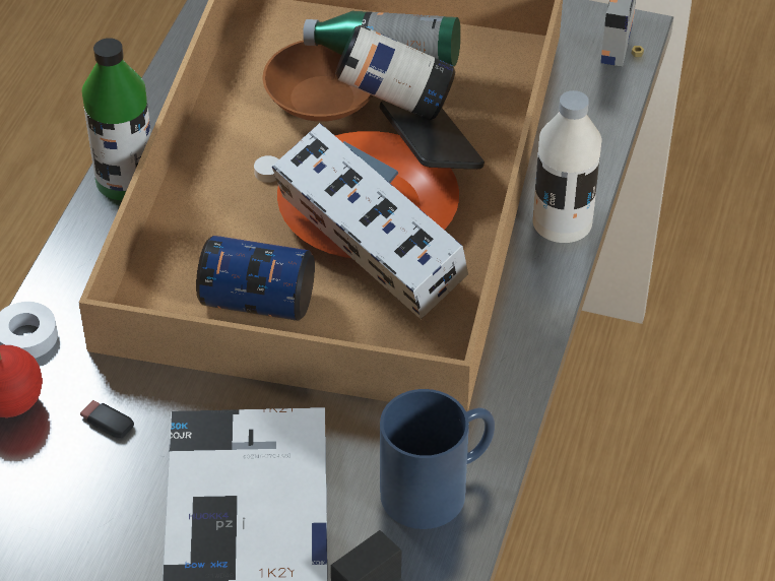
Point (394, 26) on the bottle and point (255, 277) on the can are 1.3 feet apart.
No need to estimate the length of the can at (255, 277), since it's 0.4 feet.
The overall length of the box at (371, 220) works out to 0.8 feet.
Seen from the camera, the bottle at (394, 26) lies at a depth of 7.5 feet.
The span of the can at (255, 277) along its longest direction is 0.4 feet.
